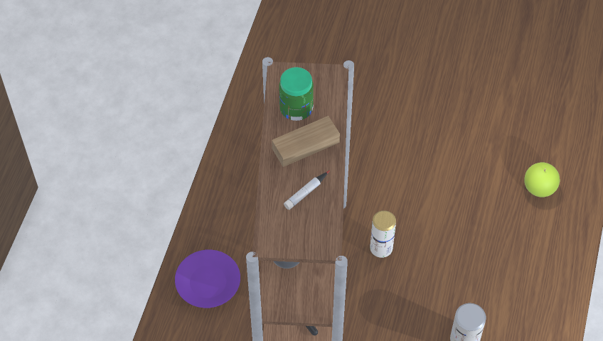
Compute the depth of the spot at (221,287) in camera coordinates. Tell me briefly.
Roughly 293 cm.
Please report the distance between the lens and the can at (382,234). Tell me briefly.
288 cm or so.
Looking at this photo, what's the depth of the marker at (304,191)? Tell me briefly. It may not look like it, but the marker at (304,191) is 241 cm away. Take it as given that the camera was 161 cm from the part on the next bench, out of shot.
It's 241 cm.
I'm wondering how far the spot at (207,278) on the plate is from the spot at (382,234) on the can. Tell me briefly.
Straight line: 42 cm.
